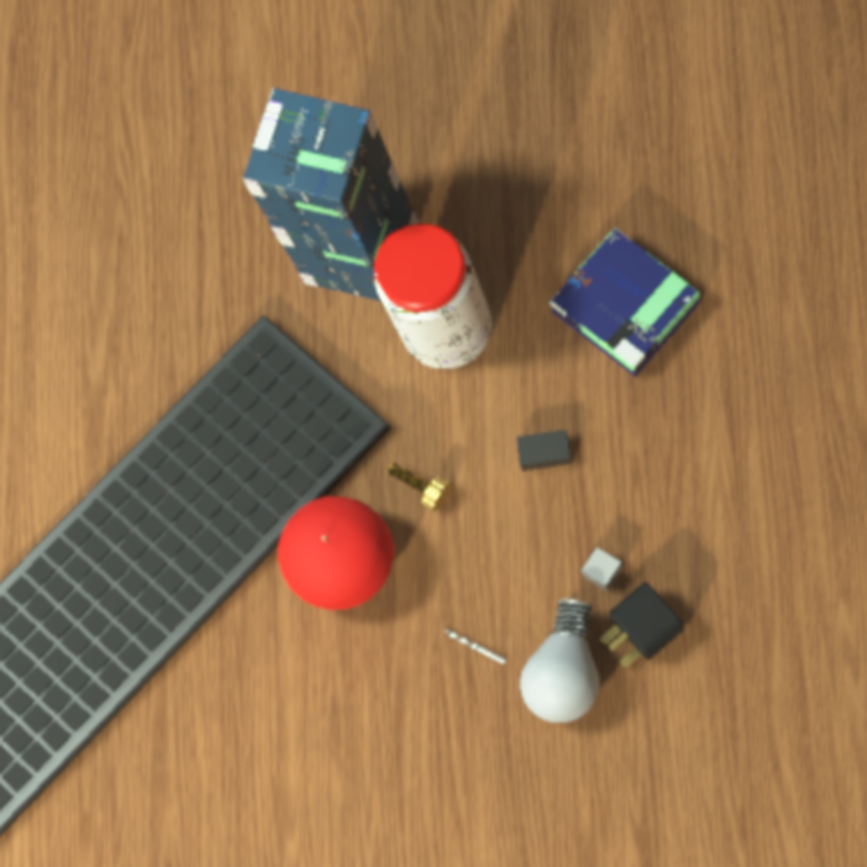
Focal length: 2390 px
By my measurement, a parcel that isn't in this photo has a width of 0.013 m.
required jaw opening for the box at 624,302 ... 0.09 m
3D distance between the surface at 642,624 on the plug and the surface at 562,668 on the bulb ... 0.07 m
